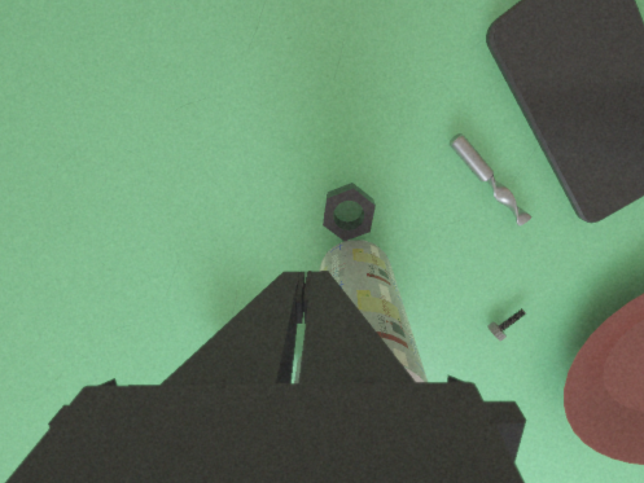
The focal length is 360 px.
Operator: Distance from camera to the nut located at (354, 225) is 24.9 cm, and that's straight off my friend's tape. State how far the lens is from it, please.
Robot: 24.9 cm
